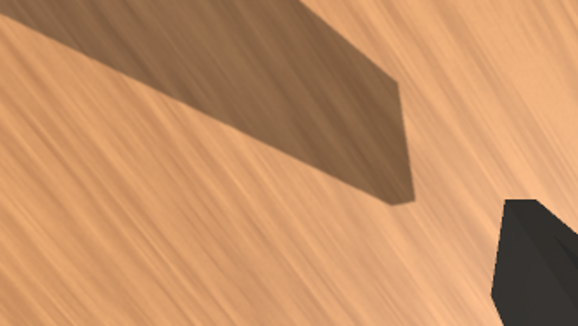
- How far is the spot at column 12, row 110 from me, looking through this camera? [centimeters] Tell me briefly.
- Roughly 12.4 cm.
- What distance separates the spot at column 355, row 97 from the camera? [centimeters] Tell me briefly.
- Roughly 13.4 cm from the viewpoint.
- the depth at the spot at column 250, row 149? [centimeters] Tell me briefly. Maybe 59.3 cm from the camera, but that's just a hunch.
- Roughly 13.3 cm from the viewpoint.
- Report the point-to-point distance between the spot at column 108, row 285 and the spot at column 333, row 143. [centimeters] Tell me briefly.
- My estimate is 4.2 cm.
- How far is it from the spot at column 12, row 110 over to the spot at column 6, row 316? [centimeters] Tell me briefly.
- That's roughly 3.3 cm.
